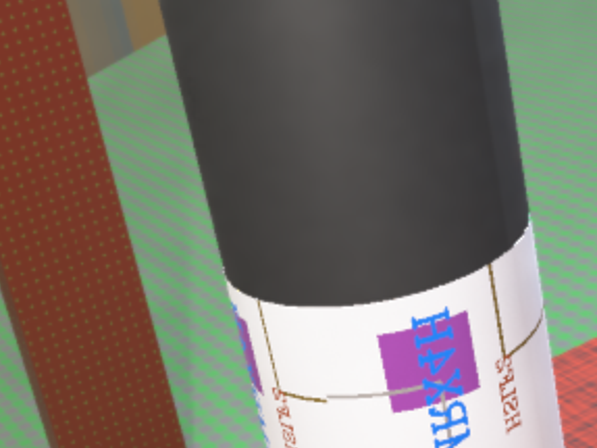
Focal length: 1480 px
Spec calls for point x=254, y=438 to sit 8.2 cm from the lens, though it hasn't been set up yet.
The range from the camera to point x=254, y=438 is 223.1 cm.
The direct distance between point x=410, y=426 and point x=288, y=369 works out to 3.6 cm.
